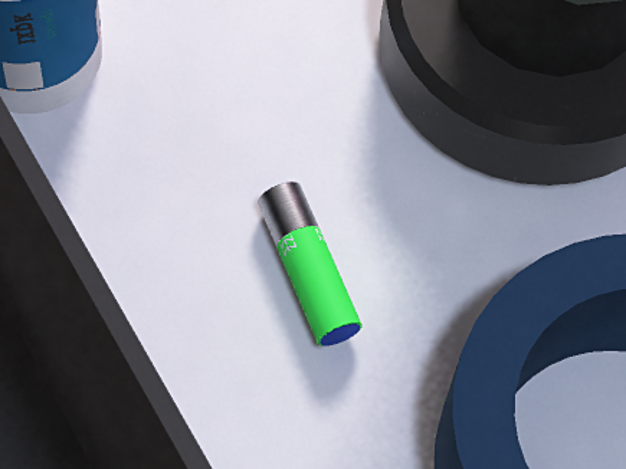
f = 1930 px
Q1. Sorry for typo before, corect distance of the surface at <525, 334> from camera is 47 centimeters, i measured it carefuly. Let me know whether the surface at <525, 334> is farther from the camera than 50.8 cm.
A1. no

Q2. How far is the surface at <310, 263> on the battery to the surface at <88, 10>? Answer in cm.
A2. roughly 8.9 cm

